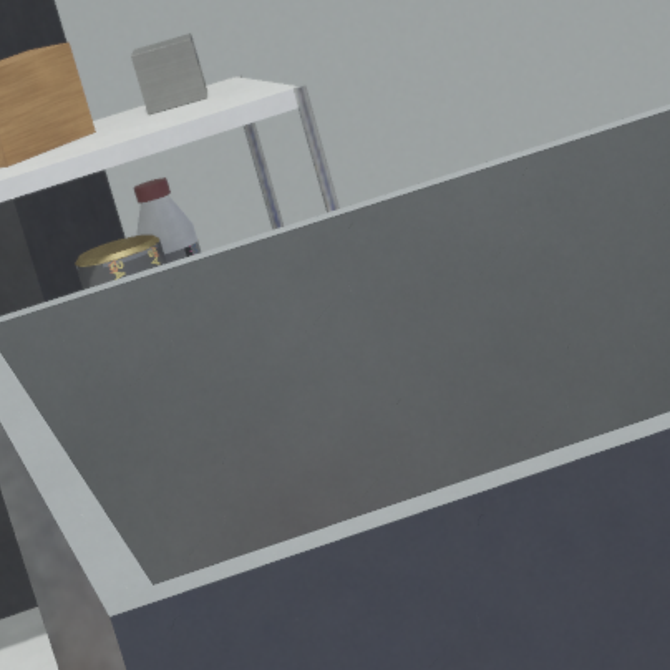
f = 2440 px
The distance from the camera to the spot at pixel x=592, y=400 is 94.8 centimeters.
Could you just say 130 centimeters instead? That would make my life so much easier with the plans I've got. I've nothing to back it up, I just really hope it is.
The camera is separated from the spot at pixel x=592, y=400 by 94.8 centimeters.
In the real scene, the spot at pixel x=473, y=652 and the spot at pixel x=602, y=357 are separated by 42.4 centimeters, point to point.
